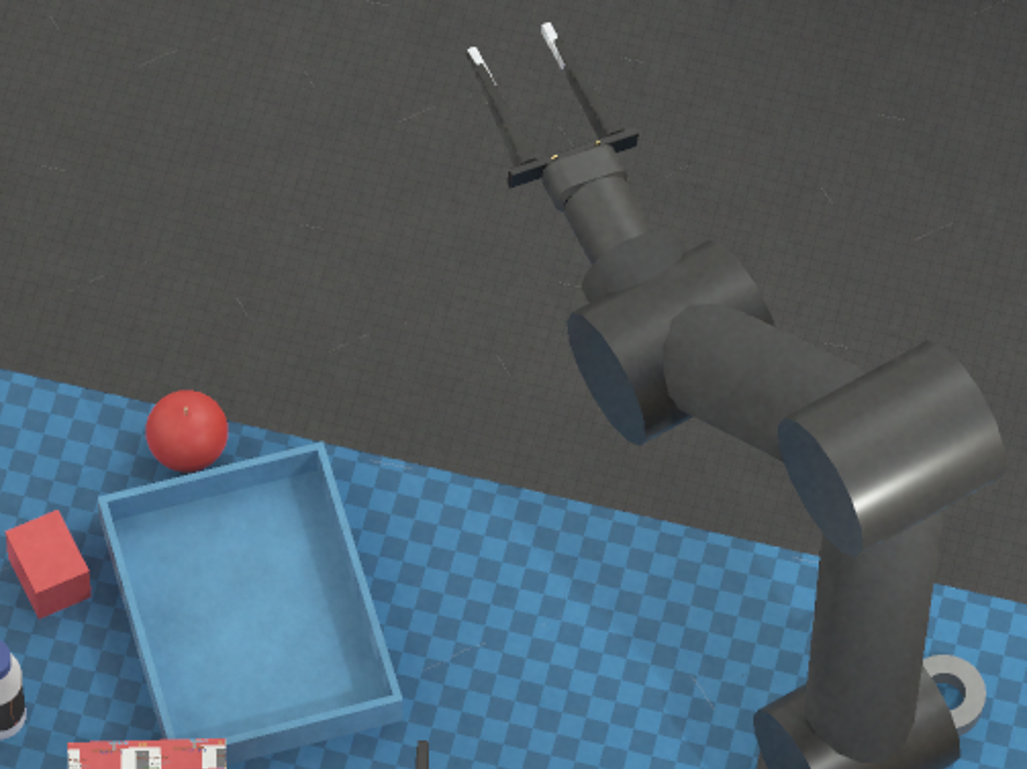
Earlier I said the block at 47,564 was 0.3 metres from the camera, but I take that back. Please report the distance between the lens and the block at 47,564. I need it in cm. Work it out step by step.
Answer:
Physical size ≈ 6.9 cm
Edge pixels: (29, 523), (67, 604)
Apparent size = √((67 - 29)² + (604 - 523)²) = 89 px
Focal length ≈ 5830 px
Distance = focal length · physical size / apparent size = 5830 · 6.9 / 89 = 452.0 cm
